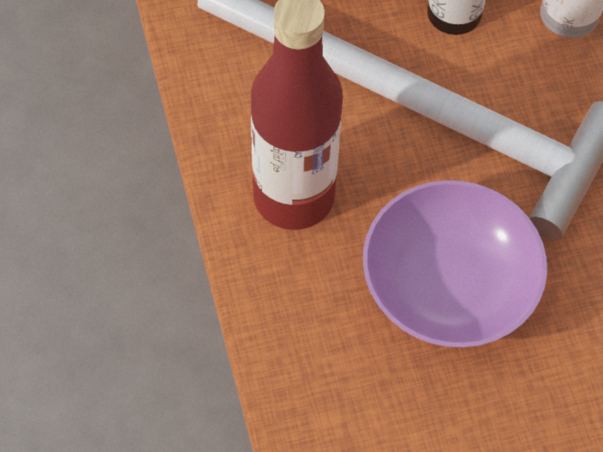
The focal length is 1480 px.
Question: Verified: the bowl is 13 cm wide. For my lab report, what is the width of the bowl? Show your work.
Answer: Actual size ≈ 13.0 cm (your figure)
There's nothing to calculate: the width is 13.0 cm.
